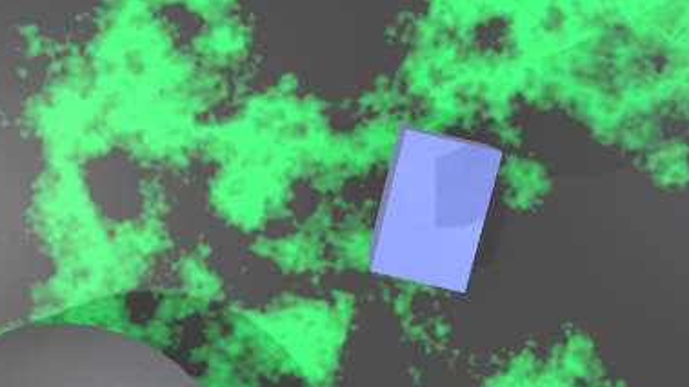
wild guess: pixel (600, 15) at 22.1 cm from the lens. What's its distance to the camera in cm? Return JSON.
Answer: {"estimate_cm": 21.9}
